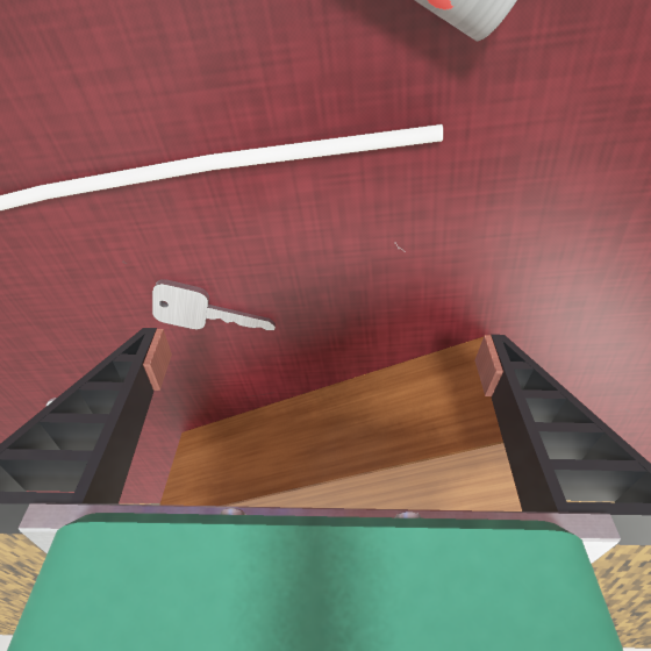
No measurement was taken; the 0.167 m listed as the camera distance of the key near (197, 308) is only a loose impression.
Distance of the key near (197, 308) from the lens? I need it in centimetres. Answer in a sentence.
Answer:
Its depth is about 19.6 centimetres.
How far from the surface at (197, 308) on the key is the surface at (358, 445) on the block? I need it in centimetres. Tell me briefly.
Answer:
Estimated: 9.2 centimetres.
